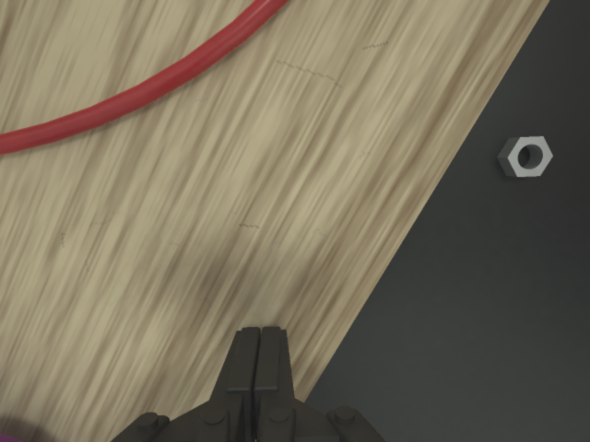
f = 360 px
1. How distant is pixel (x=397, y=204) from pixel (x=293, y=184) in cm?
3.7cm
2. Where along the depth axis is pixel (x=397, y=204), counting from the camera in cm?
12.8cm
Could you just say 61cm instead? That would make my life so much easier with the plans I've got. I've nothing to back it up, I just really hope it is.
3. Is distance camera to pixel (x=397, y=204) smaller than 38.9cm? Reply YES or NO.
YES
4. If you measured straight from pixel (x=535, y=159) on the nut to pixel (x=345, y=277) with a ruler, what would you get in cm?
7.6cm
